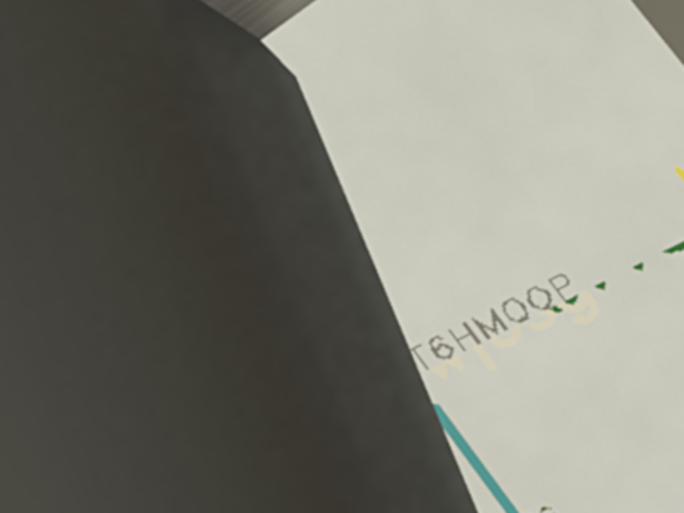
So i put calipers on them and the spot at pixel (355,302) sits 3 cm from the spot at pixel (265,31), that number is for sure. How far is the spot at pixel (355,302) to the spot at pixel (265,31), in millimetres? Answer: 30 mm
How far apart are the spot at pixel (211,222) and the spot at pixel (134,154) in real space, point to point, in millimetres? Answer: 8 mm
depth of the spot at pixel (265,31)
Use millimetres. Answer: 424 mm
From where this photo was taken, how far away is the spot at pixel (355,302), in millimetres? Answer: 405 mm
